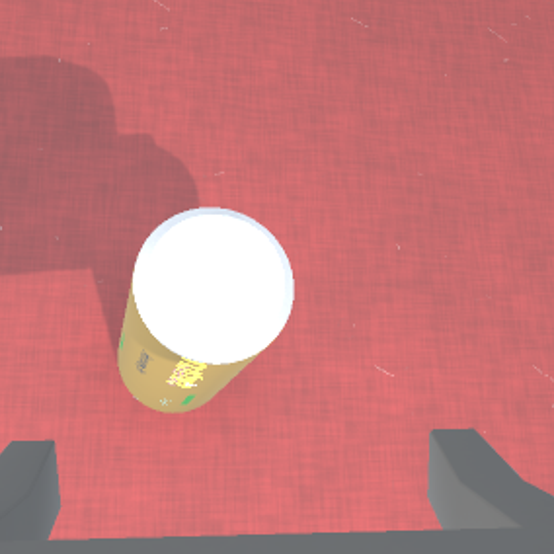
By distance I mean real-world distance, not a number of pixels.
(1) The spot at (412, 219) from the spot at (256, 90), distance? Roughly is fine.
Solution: 4 inches
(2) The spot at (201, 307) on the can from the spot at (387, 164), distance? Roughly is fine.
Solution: 9 inches
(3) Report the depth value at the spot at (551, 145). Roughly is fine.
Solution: 18 inches
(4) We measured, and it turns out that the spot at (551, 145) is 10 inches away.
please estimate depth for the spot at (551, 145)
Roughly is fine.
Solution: 10 inches
